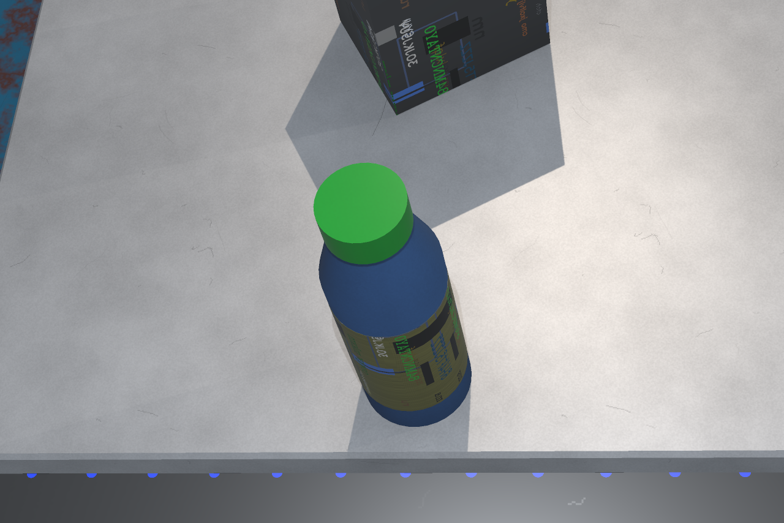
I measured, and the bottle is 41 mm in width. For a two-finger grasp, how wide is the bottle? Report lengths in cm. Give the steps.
True size: about 4.1 cm (as stated)
Answer: 4.1 cm
